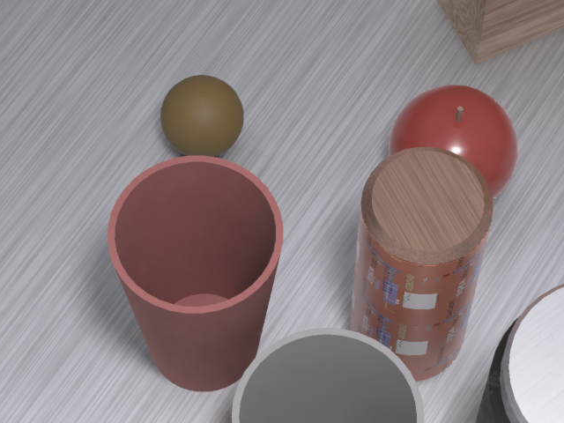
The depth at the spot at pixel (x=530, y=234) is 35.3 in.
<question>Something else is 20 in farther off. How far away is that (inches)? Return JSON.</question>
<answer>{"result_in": 55.3}</answer>
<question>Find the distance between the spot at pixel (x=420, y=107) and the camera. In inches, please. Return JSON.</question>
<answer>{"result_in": 34.2}</answer>
